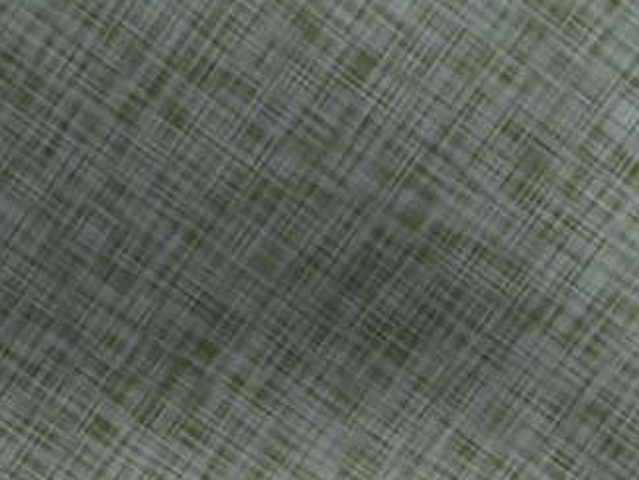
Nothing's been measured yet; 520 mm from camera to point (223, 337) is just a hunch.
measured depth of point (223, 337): 164 mm
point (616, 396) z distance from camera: 162 mm
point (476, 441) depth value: 164 mm
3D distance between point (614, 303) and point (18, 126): 113 mm
